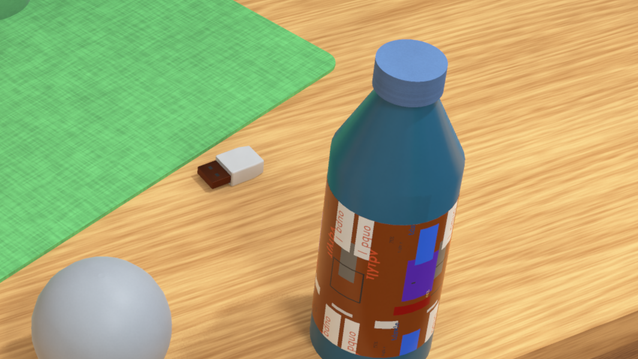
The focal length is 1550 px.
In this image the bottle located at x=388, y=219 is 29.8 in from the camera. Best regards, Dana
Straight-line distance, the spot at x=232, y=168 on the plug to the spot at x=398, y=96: 9 in.
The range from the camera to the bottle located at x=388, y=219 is 29.8 in.
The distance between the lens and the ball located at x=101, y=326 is 29.8 in.
